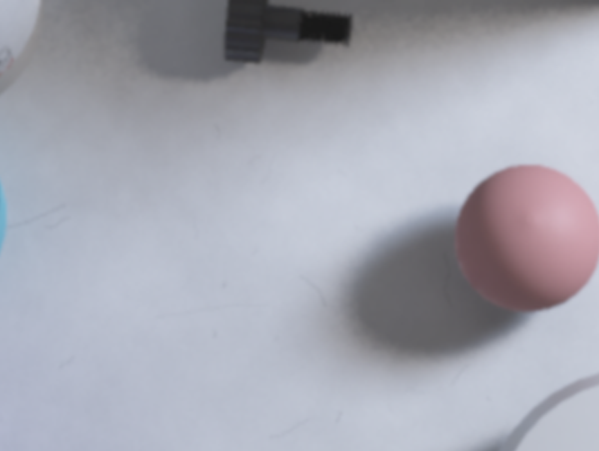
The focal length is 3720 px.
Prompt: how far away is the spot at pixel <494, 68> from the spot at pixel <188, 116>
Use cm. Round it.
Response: The distance is about 9cm.

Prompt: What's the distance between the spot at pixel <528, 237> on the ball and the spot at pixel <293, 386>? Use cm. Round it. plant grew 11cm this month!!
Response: Somewhere around 8cm.

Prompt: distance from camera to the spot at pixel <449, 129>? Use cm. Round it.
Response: It's 104cm away.

